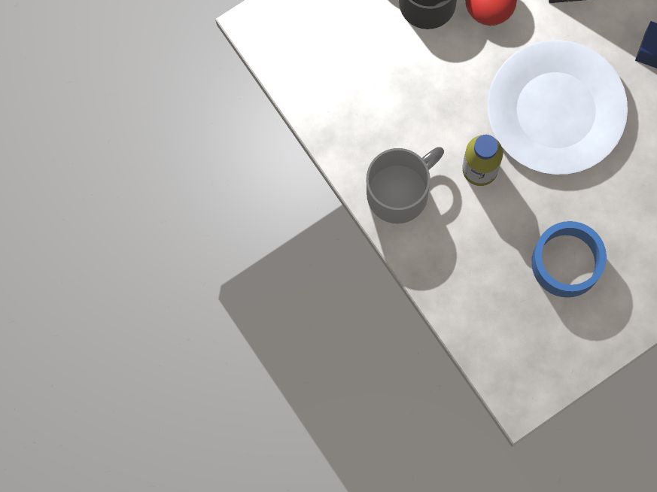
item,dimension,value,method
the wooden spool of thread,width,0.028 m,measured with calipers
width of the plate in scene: 0.19 m
